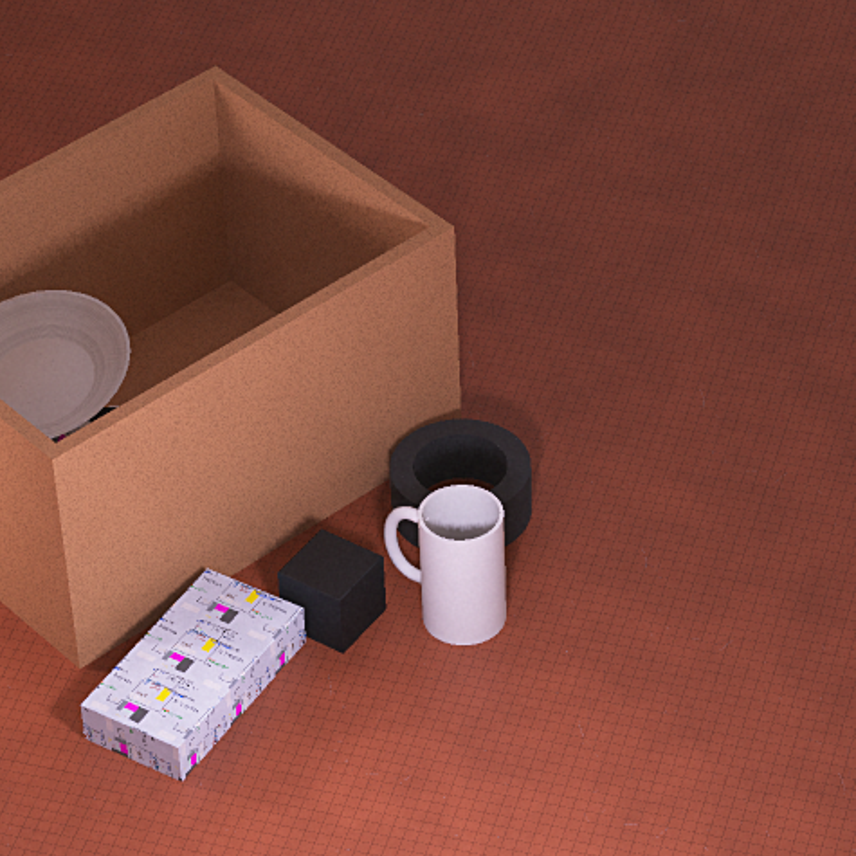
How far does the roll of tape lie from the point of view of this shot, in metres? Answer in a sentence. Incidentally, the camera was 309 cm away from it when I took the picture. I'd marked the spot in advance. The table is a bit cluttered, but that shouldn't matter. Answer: In camera coordinates, the roll of tape has a depth of 3.09 m.
